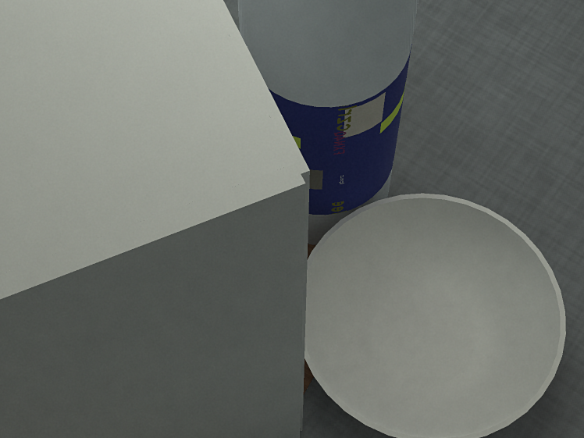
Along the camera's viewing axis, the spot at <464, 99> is 75.8 cm out.
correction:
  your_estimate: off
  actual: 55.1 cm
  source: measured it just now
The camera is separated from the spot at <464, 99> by 55.1 cm.
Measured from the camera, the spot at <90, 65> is 29.9 cm away.
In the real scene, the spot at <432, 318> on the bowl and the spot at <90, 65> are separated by 24.1 cm, point to point.
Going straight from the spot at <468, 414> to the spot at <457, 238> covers 7.7 cm.
